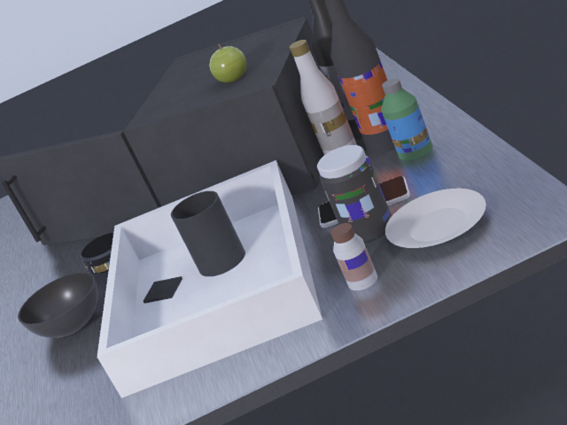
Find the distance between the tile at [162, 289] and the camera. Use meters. 1.56 m or so.
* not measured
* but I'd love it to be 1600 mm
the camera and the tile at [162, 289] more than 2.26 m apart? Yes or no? no
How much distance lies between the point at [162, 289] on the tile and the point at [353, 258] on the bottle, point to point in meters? I'd say 0.37 m.
